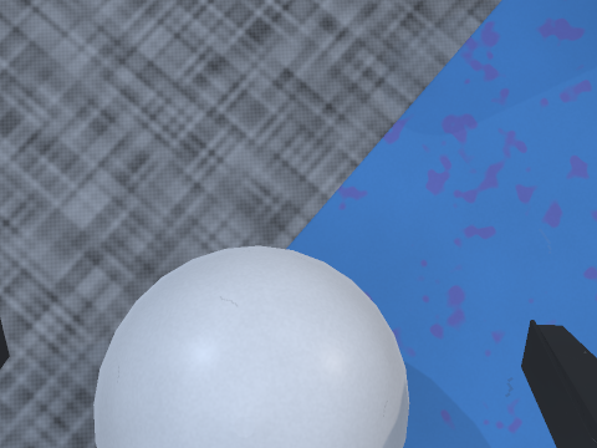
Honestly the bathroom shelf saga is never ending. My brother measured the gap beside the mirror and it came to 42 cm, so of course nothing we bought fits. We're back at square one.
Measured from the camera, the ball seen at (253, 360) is 11 cm away.
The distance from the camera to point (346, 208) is 18 cm.
